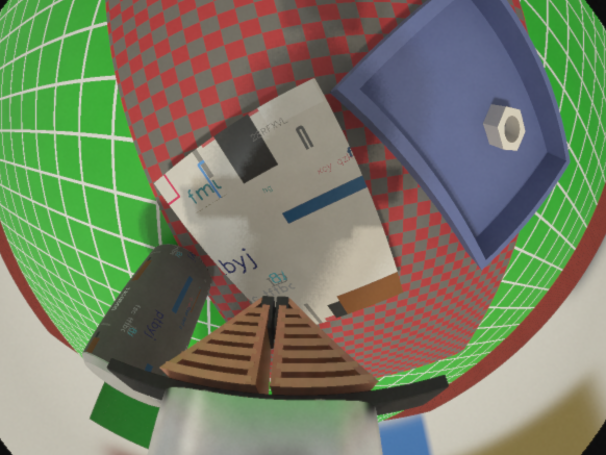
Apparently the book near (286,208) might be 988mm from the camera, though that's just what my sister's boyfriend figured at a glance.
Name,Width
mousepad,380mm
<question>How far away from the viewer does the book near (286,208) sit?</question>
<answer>136mm</answer>
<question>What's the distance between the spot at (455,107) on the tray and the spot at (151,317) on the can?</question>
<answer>244mm</answer>
